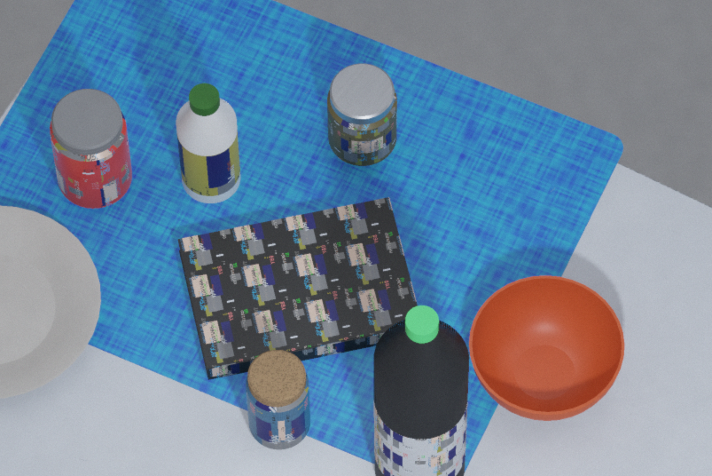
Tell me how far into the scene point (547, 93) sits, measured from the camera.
4.5 m
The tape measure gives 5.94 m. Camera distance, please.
5.94 m
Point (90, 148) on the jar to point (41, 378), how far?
0.3 m
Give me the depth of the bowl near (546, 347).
4.79 m
